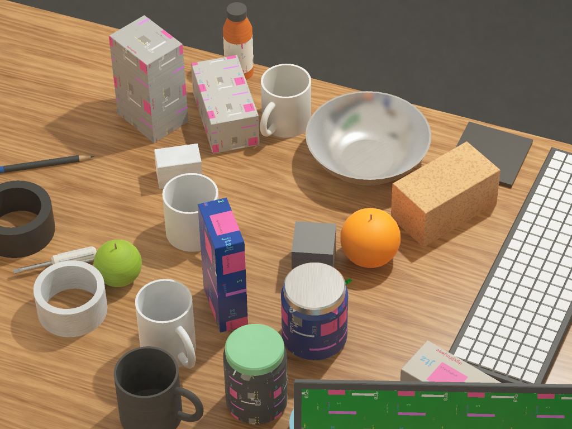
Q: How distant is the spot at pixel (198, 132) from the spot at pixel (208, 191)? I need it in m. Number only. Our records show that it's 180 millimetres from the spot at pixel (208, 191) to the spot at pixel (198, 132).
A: 0.18
